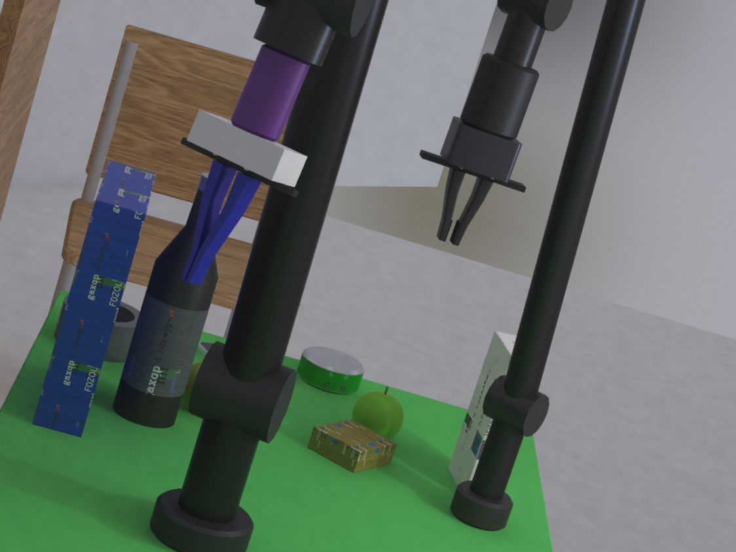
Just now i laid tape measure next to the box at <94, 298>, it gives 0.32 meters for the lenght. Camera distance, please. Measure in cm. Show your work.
Physical span ≈ 32.0 cm (as stated)
Edges: (57, 430), (132, 167)
Apparent span = √((132 - 57)² + (430 - 167)²) = 273 px
Focal length ≈ 2280 px
Distance from the camera = focal length × physical span / apparent span = 2280 × 32.0 / 273 = 267.3 cm
